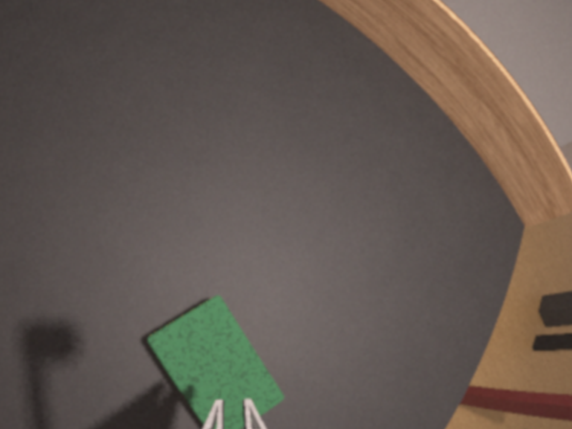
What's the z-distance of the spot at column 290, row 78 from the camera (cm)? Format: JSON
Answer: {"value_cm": 37.2}
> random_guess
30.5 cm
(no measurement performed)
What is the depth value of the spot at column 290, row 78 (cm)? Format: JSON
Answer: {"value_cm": 37.2}
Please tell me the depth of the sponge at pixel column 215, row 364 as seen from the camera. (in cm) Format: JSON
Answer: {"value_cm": 21.4}
